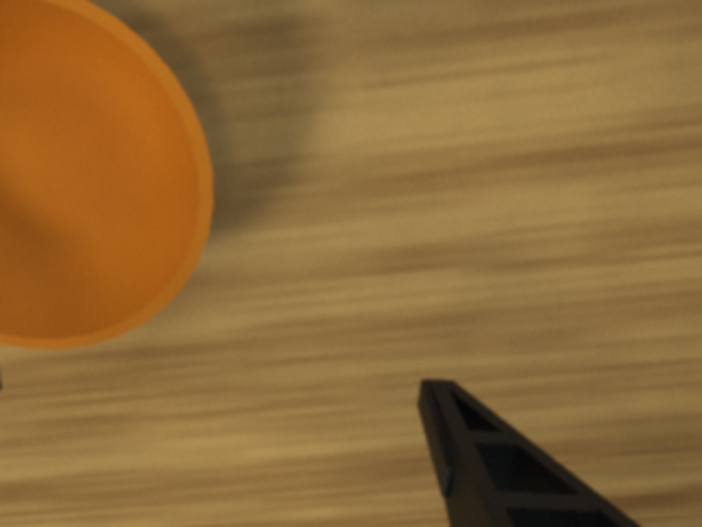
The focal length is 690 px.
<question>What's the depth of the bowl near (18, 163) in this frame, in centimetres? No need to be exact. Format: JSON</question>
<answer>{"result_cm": 16}</answer>
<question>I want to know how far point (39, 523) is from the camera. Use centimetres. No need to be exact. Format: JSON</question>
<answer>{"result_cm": 22}</answer>
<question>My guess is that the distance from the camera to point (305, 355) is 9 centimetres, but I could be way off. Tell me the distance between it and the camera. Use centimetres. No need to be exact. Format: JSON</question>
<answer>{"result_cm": 20}</answer>
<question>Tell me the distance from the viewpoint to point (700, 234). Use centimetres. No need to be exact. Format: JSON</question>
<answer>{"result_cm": 19}</answer>
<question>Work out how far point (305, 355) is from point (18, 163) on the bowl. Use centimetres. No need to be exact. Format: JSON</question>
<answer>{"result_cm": 9}</answer>
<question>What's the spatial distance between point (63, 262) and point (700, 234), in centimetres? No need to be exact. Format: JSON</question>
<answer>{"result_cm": 16}</answer>
